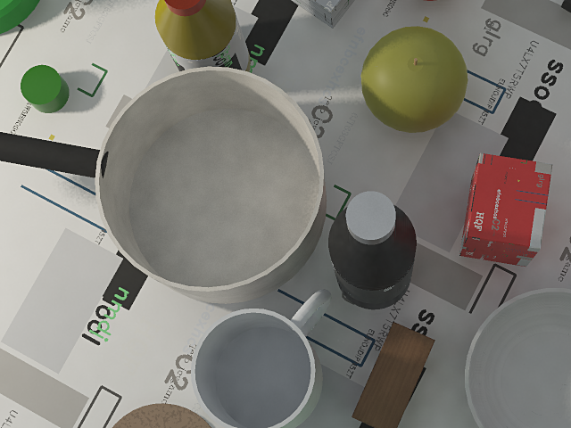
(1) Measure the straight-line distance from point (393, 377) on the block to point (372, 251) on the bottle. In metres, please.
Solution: 0.169 metres.
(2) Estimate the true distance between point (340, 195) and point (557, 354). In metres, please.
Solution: 0.211 metres.
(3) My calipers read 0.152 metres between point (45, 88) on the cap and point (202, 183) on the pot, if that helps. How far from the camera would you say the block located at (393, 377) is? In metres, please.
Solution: 0.855 metres.
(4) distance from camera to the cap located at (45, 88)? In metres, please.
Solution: 0.94 metres.
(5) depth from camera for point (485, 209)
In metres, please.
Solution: 0.828 metres.
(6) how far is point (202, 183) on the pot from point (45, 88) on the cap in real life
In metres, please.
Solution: 0.152 metres.
